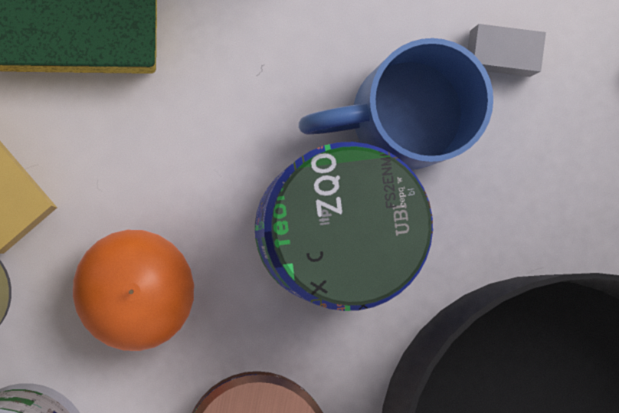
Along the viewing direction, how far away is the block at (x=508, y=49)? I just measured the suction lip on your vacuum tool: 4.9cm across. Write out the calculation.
True size ≈ 4.2 cm
Edge pixels: (468, 45), (542, 55)
Size in the image = √((542 − 468)² + (55 − 45)²) = 75 px
Focal length ≈ 1540 px
Depth = focal length × true size ÷ size in the image = 1540 × 4.2 ÷ 75 = 86.2 cm
